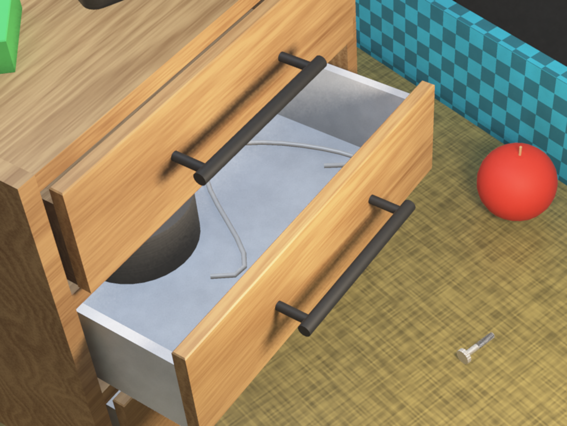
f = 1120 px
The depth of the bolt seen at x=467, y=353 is 38.8 inches.
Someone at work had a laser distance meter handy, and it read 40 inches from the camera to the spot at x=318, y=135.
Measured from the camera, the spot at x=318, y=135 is 40 inches away.
